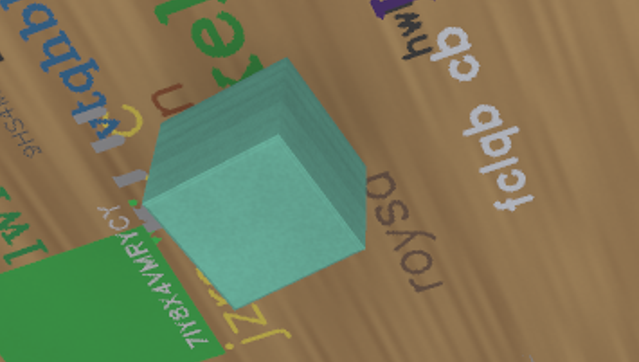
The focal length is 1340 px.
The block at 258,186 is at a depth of 0.198 meters.
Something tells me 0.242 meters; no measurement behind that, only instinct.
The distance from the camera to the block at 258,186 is 0.198 meters.
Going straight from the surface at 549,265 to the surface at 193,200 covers 0.07 meters.
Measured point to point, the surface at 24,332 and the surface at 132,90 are 0.056 meters apart.
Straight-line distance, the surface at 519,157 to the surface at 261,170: 0.049 meters.
